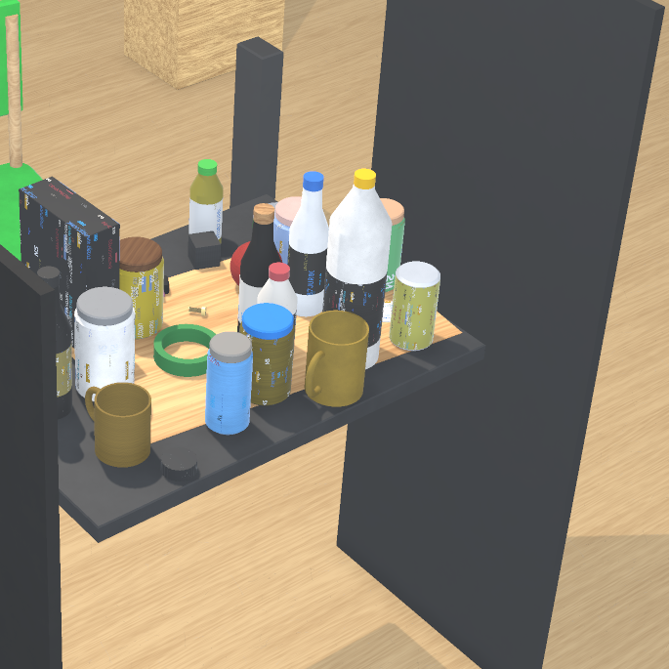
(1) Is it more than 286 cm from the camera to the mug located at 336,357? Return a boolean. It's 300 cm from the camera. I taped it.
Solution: True
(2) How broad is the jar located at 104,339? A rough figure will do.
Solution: 9 cm wide.
